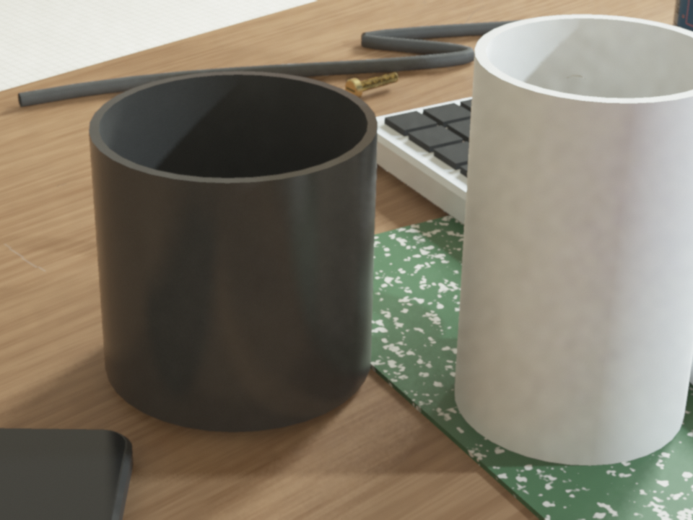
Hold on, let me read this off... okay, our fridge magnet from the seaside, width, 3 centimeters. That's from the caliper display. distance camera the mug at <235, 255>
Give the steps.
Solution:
Real size: about 8.4 cm
Opposite edges: (97, 252), (373, 252)
Apparent size = 373 - 97 = 276 px
Focal length: about 1490 px
Distance from the camera = focal length * real size / apparent size = 1490 * 8.4 / 276 = 45.3 cm
